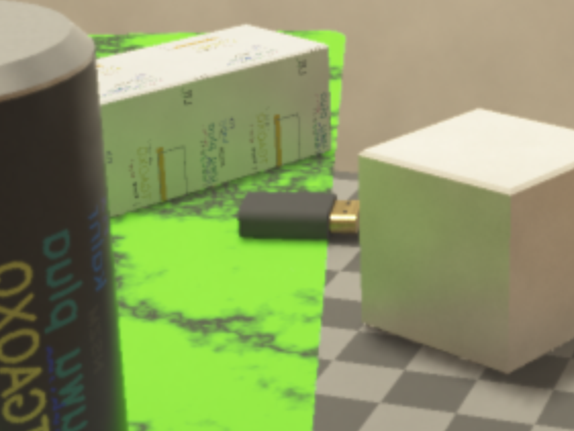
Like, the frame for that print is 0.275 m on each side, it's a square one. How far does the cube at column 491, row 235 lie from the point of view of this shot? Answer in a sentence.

Measured from the camera, the cube at column 491, row 235 is 0.404 m away.

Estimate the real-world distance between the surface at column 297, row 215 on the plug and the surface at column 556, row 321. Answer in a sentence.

Going straight from the surface at column 297, row 215 on the plug to the surface at column 556, row 321 covers 0.109 m.

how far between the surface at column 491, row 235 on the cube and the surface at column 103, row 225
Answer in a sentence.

Measured in 3D, the distance from the surface at column 491, row 235 on the cube to the surface at column 103, row 225 is 0.123 m.

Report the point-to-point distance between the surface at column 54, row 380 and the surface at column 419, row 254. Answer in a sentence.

The direct distance between the surface at column 54, row 380 and the surface at column 419, row 254 works out to 0.142 m.

